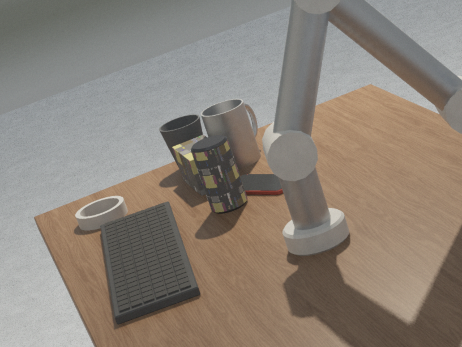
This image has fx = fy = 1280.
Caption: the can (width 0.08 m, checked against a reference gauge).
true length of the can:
0.16 m
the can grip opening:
0.08 m
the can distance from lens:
2.68 m
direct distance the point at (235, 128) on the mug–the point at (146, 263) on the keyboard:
0.52 m
